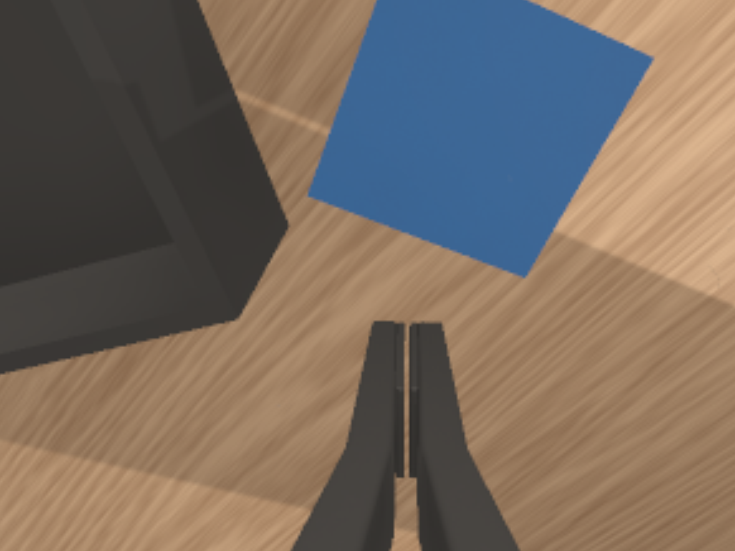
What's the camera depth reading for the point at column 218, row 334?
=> About 163 millimeters.
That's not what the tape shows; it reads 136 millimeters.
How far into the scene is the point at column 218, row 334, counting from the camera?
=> 136 millimeters.
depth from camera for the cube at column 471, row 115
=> About 66 millimeters.
